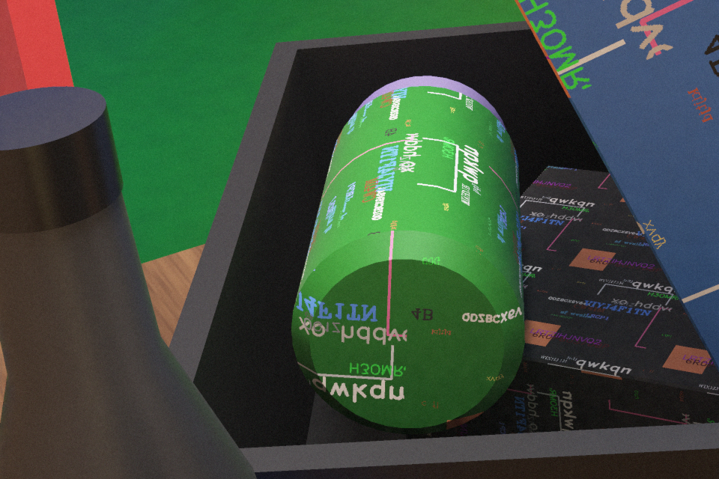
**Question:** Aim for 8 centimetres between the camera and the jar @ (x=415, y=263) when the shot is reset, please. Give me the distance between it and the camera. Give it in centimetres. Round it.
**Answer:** 42 centimetres

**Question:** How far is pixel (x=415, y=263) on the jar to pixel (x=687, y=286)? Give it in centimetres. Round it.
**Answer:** 7 centimetres

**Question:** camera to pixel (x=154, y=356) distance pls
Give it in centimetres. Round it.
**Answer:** 30 centimetres

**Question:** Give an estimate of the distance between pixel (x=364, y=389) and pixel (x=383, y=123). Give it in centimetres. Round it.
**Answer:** 10 centimetres

